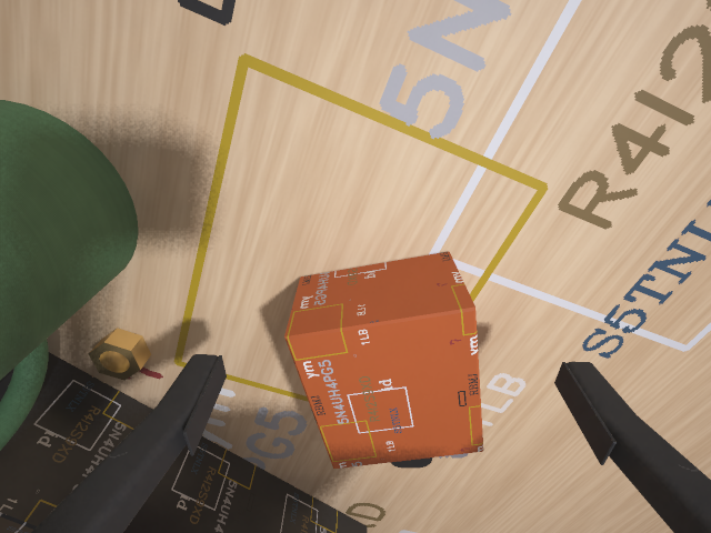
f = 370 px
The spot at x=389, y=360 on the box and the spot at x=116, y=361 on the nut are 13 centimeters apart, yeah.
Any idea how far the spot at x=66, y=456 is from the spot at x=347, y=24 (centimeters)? I get 19.4 centimeters.
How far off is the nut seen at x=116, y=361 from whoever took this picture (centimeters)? That's 17.1 centimeters.
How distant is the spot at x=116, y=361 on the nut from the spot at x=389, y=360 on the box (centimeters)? Straight line: 13 centimeters.
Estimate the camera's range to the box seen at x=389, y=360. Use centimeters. 12.4 centimeters from the camera.
